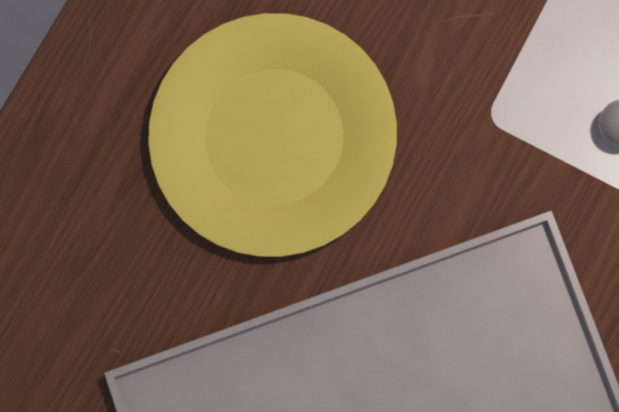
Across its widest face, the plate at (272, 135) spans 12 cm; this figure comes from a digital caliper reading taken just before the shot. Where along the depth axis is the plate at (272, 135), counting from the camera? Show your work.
Physical span ≈ 12.0 cm (as stated)
Opposite edges: (149, 135), (396, 135)
Span in the image = 396 - 149 = 247 px
Focal length ≈ 1470 px
Depth = focal length × physical span / span in the image = 1470 × 12.0 / 247 = 71.4 cm
